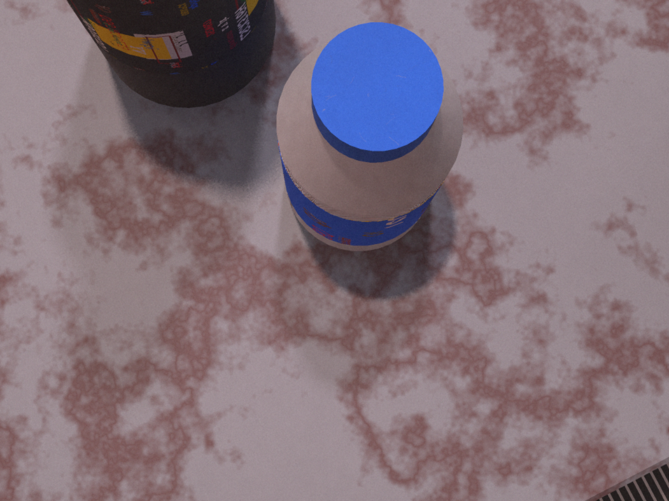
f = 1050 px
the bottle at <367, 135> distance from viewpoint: 9.3 inches
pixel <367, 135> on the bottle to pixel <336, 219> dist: 2.1 inches
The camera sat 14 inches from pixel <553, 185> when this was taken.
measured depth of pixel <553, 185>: 14 inches
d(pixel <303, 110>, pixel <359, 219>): 1.4 inches
